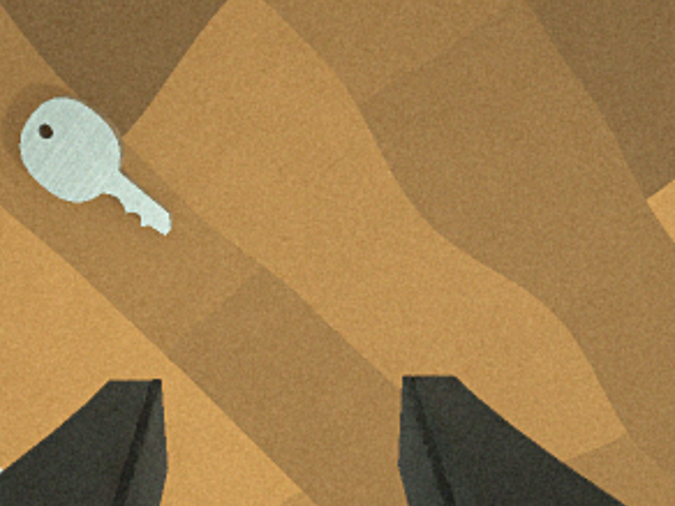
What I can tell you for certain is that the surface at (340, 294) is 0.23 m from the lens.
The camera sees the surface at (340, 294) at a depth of 0.23 m.
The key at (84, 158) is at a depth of 0.22 m.
